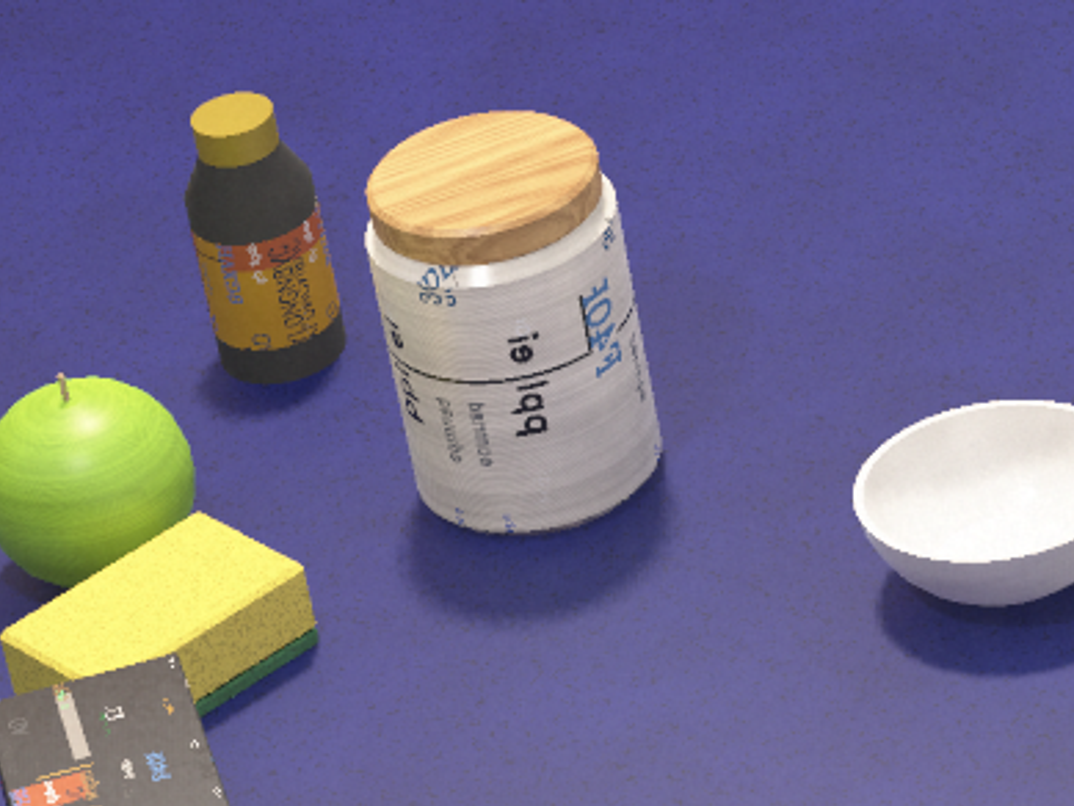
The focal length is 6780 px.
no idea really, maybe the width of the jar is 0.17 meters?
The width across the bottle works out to 0.05 meters.
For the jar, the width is 0.09 meters.
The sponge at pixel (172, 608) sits 2.3 meters from the camera.
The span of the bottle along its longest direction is 0.11 meters.
